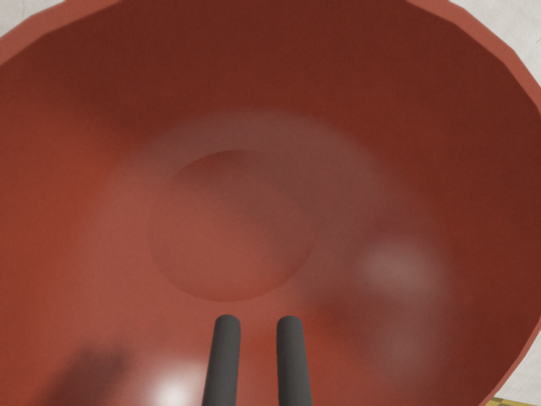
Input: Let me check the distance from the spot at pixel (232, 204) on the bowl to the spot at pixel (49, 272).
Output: 69 millimetres
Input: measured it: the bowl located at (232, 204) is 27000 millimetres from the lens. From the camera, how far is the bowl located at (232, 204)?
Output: Roughly 153 millimetres. The 27000 millimetres figure must have the wrong number or unit.
